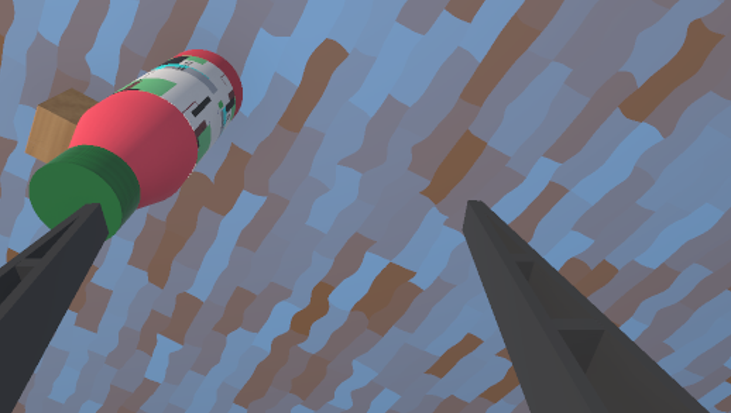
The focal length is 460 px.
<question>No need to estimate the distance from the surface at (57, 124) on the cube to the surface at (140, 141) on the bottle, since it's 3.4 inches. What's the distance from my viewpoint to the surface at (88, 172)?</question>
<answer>4.3 inches</answer>
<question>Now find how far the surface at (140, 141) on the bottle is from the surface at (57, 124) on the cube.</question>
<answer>3.4 inches</answer>
